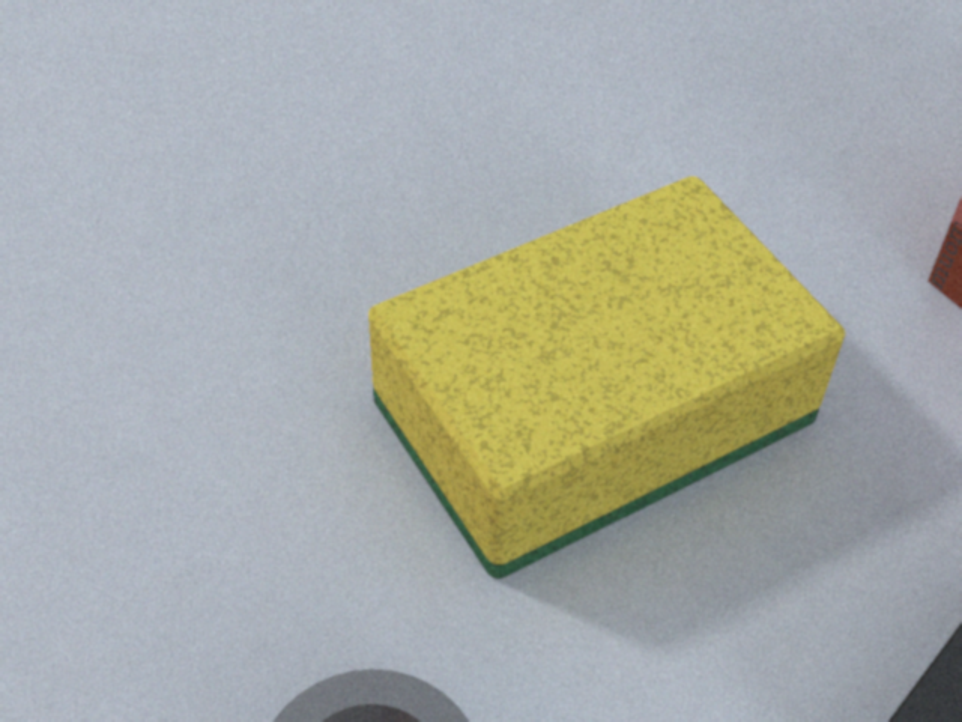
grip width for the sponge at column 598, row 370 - 0.07m.
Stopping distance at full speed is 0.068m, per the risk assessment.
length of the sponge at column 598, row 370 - 0.11m.
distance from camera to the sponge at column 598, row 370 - 0.34m.
